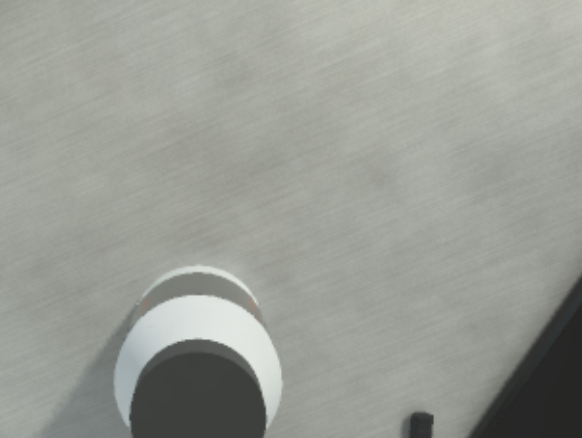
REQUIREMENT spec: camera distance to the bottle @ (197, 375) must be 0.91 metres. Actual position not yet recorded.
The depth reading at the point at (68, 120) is 0.269 metres.
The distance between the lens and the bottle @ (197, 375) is 0.187 metres.
